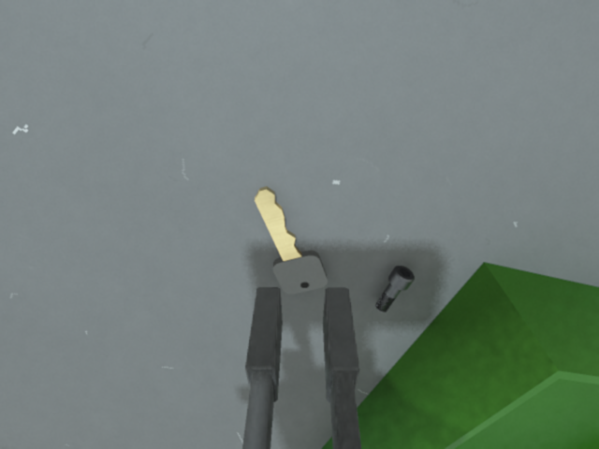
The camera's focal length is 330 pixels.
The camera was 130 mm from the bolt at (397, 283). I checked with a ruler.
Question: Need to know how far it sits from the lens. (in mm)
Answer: 130 mm

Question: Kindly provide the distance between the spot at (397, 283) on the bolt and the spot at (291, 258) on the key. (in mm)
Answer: approximately 43 mm

